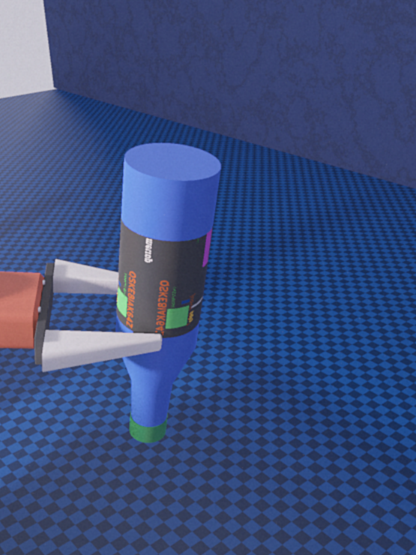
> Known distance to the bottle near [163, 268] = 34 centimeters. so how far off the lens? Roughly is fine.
34 centimeters
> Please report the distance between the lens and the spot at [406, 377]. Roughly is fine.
163 centimeters
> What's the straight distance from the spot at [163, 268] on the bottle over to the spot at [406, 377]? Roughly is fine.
141 centimeters
